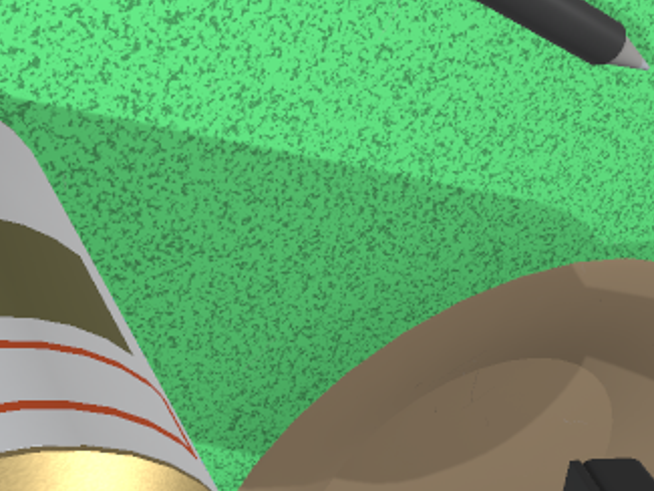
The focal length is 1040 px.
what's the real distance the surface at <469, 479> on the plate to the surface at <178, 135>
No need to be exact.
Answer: 0.18 m
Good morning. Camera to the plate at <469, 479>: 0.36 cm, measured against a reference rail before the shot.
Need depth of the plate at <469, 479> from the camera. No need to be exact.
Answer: It looks closer to 0.36 m, so I'd double-check that 0.36 cm.
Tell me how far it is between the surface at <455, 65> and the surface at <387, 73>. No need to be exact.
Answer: 0.02 m
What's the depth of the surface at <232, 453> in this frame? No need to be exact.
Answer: 0.3 m
